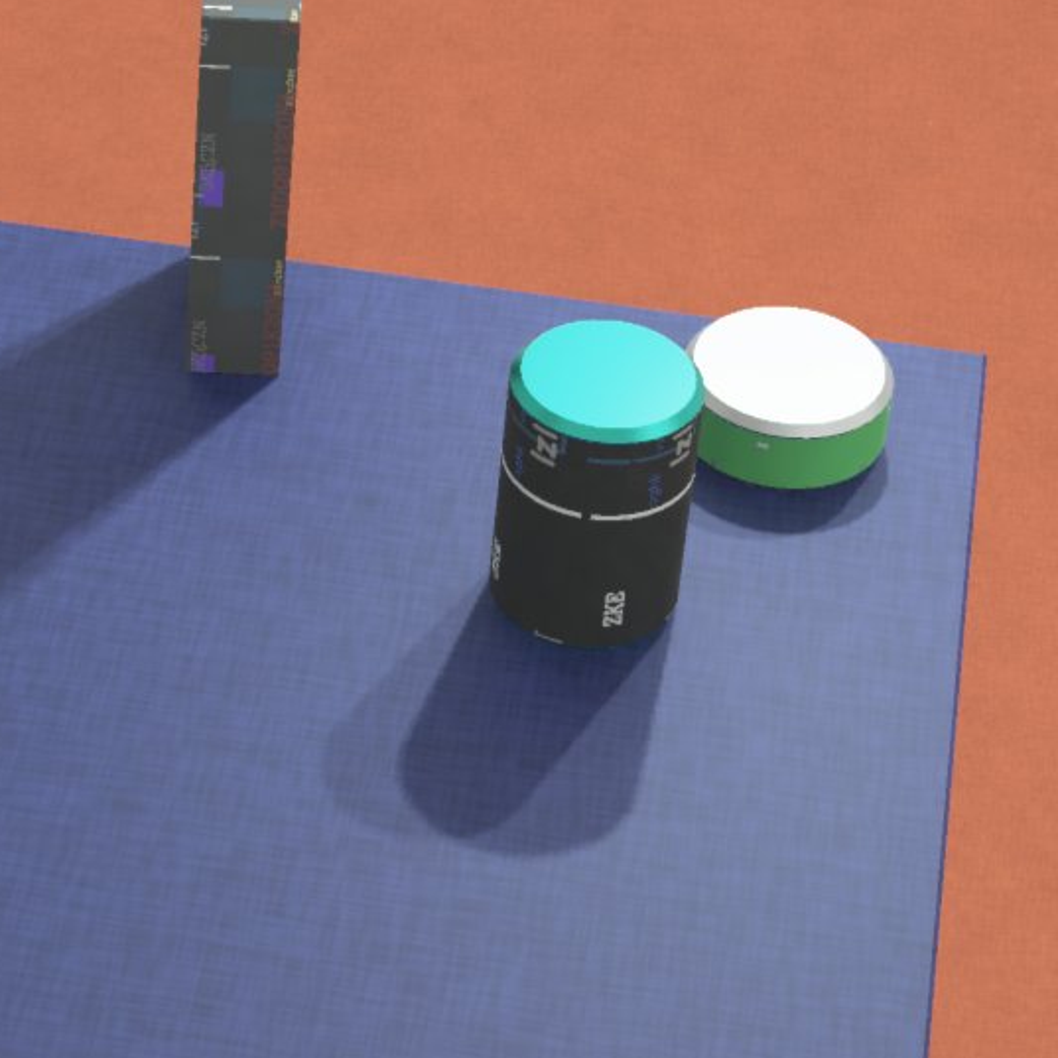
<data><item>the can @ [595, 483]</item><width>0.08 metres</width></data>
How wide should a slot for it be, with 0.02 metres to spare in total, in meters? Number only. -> 0.1
